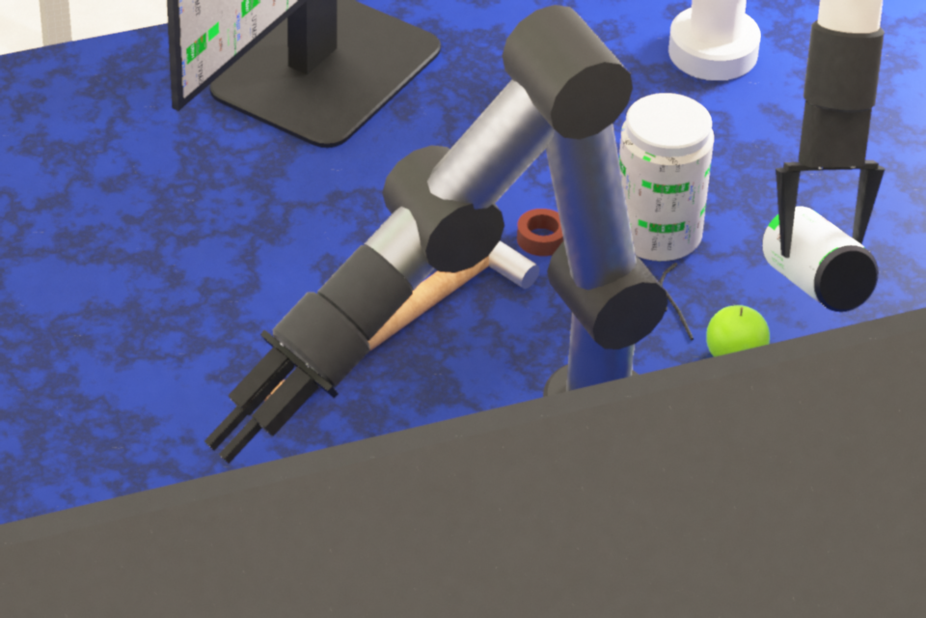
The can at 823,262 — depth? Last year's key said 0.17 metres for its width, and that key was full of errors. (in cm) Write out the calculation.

True span ≈ 6.5 cm
Edge pixels: (798, 286), (841, 231)
Apparent span = √((841 - 798)² + (286 - 231)²) = 70 px
Focal length ≈ 2850 px
Depth = focal length × true span / apparent span = 2850 × 6.5 / 70 = 264.6 cm
